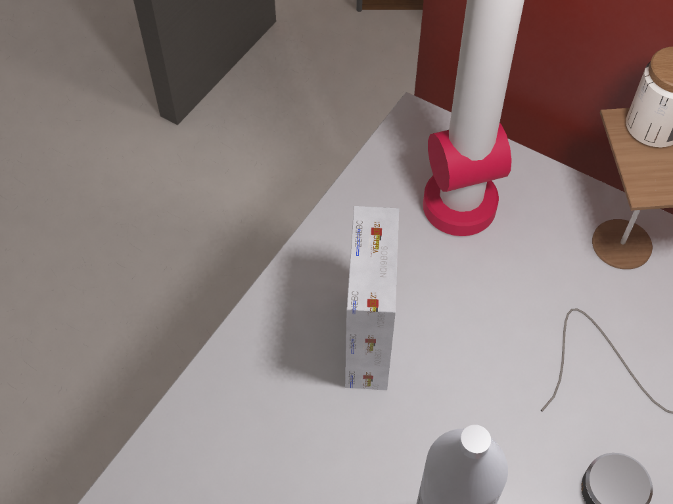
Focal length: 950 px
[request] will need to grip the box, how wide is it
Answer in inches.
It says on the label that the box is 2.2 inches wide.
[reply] 2.2 inches wide.
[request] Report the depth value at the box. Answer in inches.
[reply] It's 44.3 inches away.
